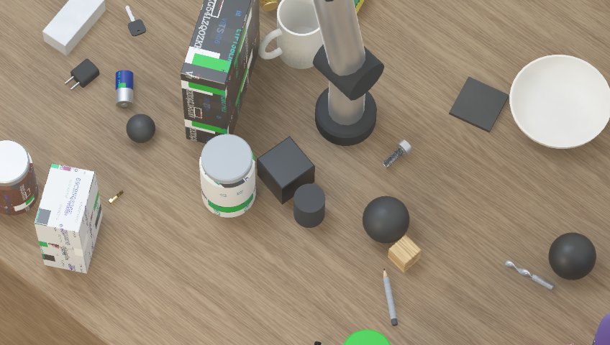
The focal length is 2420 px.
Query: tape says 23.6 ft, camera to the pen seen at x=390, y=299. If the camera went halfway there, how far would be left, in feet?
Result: 11.8 ft
